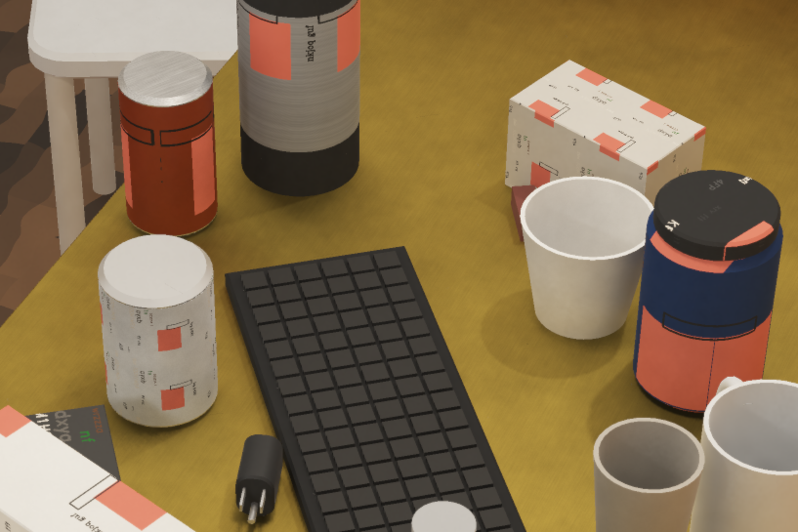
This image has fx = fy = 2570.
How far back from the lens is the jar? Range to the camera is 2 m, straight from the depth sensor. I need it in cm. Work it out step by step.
Distance from the camera ≈ 200.0 cm (your figure)
So the depth is 200.0 cm.
